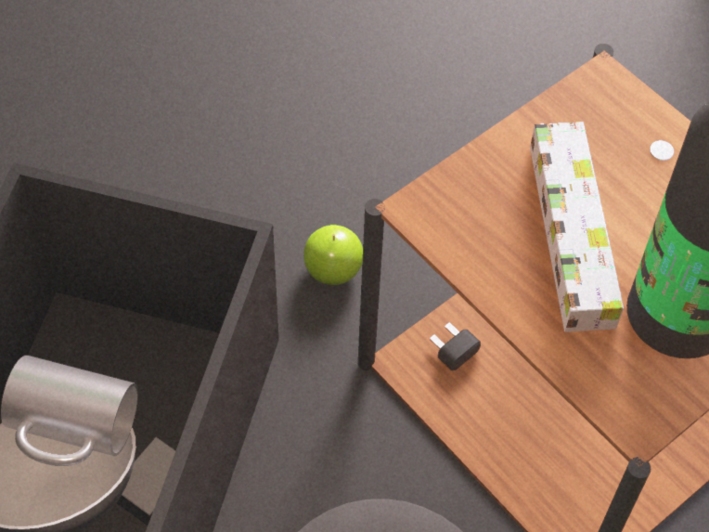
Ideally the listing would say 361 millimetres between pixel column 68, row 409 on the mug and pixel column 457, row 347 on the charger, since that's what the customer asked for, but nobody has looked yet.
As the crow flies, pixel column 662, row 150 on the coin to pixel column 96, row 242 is 557 millimetres.
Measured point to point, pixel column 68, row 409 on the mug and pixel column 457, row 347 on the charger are 411 millimetres apart.
